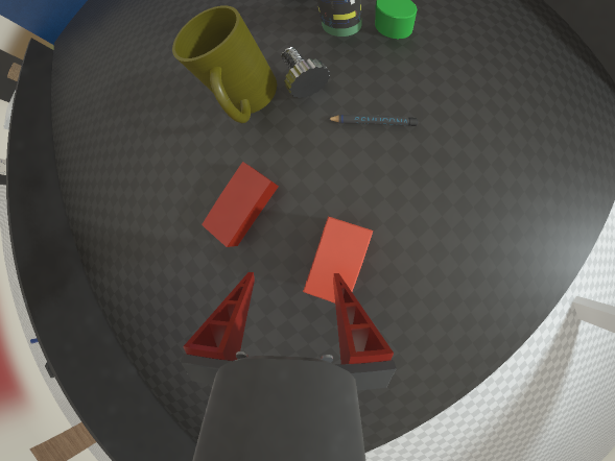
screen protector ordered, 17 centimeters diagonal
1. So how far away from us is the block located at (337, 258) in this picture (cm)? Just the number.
19.3
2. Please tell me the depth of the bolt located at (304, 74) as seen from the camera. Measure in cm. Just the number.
21.3
